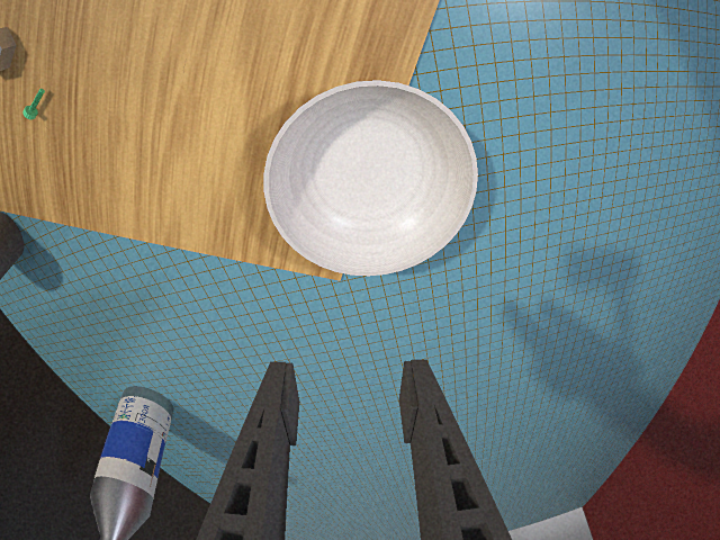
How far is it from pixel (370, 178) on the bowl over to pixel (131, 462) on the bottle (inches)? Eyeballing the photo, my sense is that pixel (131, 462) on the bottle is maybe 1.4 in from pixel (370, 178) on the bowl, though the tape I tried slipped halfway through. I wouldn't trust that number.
14.2 in
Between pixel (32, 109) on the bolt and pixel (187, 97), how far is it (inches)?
5 in
